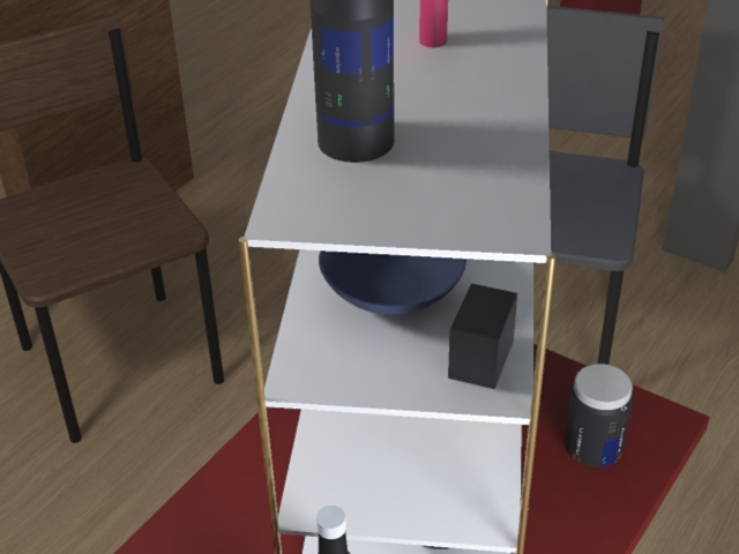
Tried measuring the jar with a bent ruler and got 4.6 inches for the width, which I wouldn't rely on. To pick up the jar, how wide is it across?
3.2 inches.
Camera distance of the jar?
60.6 inches.
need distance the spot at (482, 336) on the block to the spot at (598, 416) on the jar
19.3 inches.
